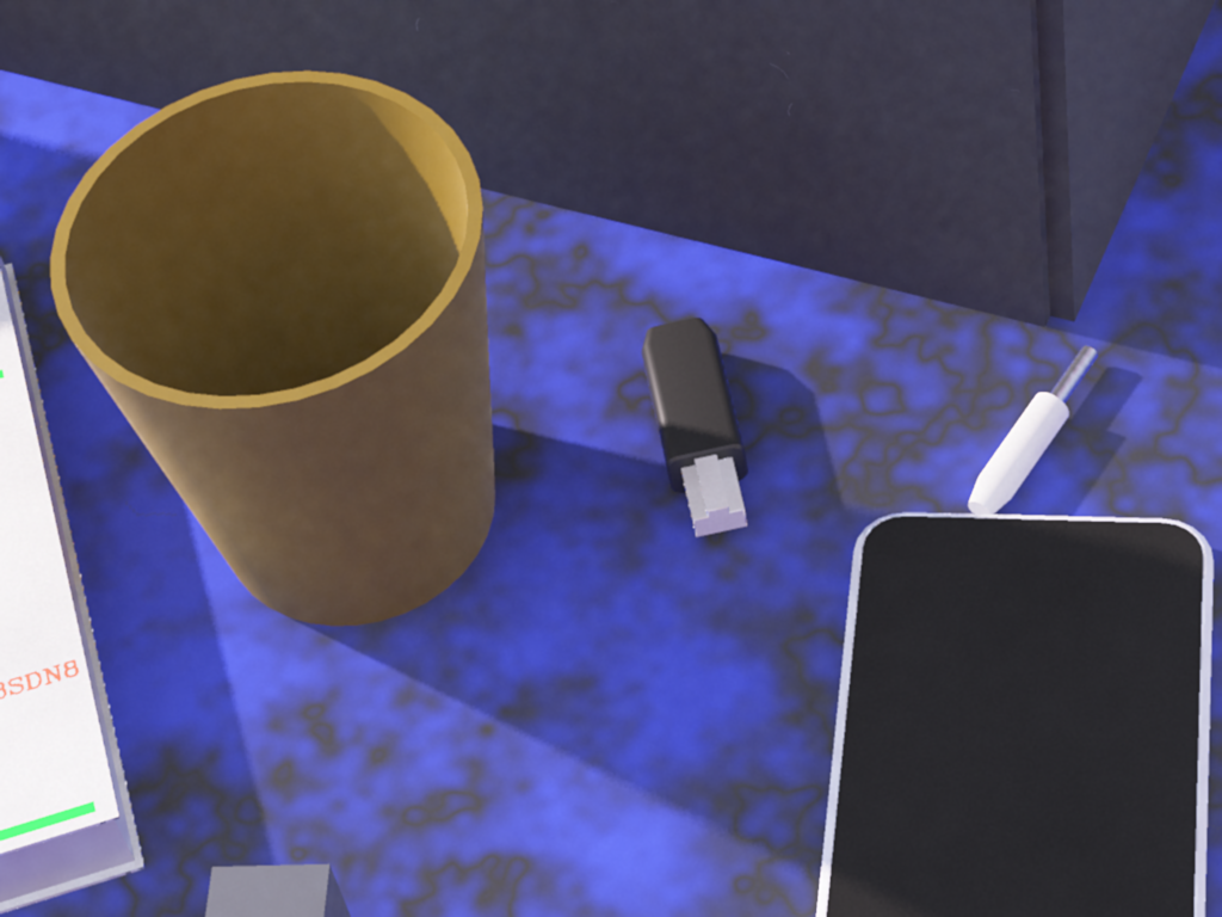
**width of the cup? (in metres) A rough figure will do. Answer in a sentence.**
The width across the cup works out to 0.08 m.

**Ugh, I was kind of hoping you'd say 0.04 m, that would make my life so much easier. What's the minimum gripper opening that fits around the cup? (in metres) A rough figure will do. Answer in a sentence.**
The cup has a width of 0.08 m.

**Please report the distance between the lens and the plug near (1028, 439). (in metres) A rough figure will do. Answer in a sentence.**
The range from the camera to the plug near (1028, 439) is 0.73 m.

